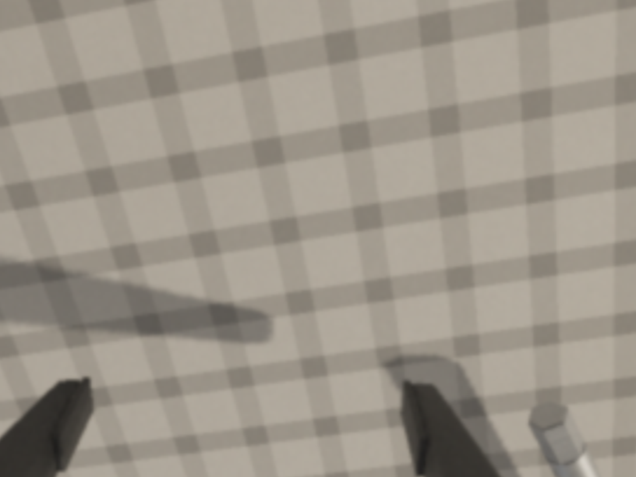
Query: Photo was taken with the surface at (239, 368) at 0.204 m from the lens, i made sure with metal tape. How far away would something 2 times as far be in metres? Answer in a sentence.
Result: Going by the figure you gave, it's 0.408 m.
